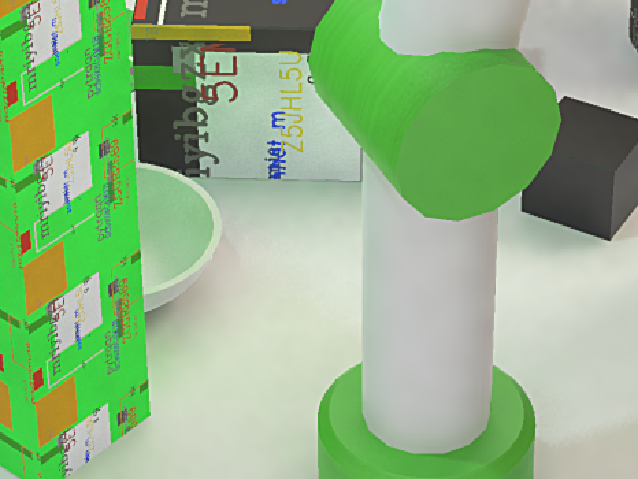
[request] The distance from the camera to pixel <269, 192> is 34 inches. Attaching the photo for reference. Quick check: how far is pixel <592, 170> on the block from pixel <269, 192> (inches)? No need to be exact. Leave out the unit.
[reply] 4
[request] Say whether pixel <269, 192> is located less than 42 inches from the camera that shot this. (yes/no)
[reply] Yes
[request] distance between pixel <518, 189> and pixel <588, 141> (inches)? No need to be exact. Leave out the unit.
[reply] 6
